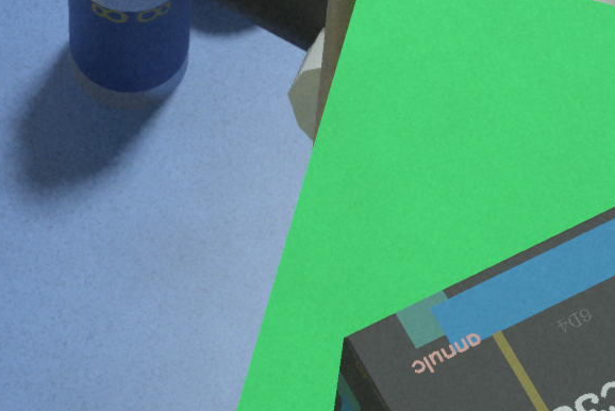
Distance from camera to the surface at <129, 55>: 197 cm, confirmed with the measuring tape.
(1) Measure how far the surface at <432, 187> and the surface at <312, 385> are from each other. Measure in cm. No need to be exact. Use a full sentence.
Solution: The surface at <432, 187> and the surface at <312, 385> are 8 cm apart.
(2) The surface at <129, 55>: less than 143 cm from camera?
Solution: No
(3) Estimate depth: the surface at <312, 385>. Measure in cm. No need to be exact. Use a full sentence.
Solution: The surface at <312, 385> sits 127 cm from the camera.
